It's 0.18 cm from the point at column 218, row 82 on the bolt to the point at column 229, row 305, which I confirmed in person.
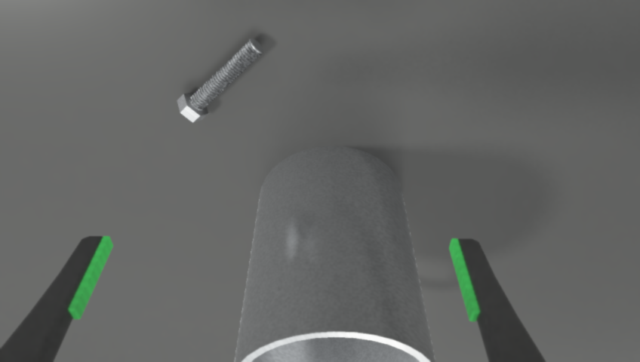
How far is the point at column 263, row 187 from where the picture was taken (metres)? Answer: About 0.254 m.
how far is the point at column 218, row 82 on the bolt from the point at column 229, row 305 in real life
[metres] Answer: I think there's been a mix-up: it looks like 0.179 m, not 0.18 cm.
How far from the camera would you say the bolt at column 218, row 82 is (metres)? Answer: About 0.208 m.
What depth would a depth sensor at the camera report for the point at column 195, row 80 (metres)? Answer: About 0.218 m.
